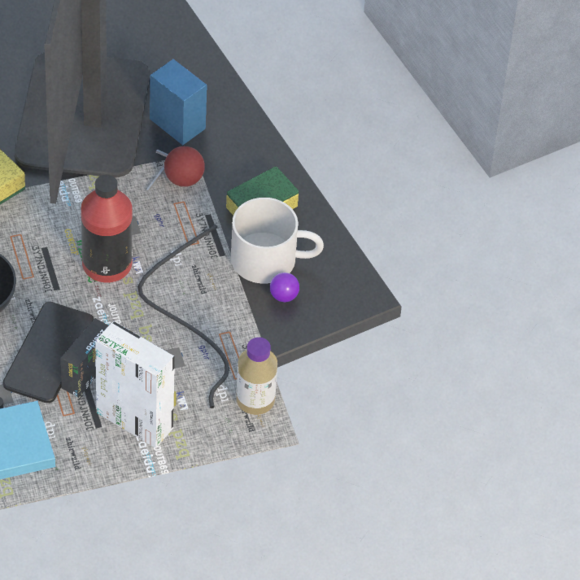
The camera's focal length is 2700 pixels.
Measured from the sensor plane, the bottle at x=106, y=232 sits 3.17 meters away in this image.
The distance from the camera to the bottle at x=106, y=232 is 3.17 meters.
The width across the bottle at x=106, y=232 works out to 0.06 meters.
